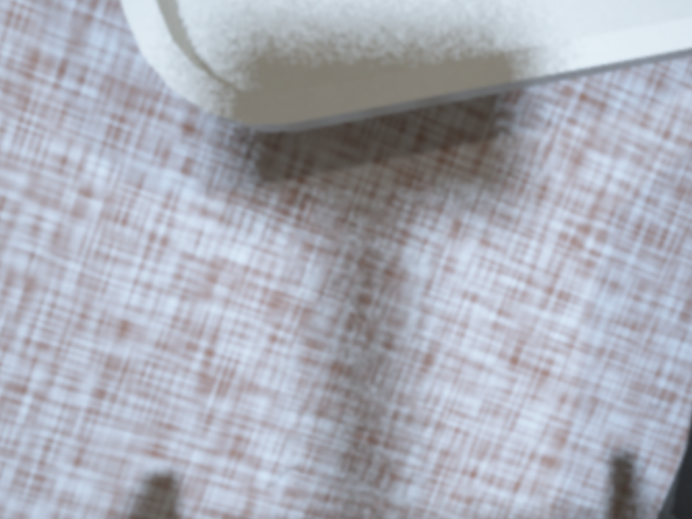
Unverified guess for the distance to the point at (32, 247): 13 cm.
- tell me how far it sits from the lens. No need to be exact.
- 17 cm
